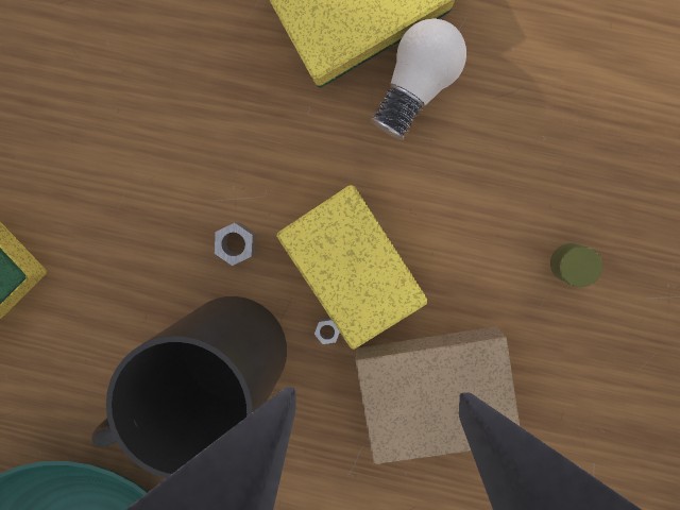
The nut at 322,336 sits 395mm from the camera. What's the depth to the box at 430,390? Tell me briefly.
368mm.
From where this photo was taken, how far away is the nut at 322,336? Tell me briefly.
395mm from the camera.
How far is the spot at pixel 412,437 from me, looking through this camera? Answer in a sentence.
The camera is 372mm from the spot at pixel 412,437.
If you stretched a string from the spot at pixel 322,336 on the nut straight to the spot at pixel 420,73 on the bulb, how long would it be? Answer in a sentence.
I get 185mm.
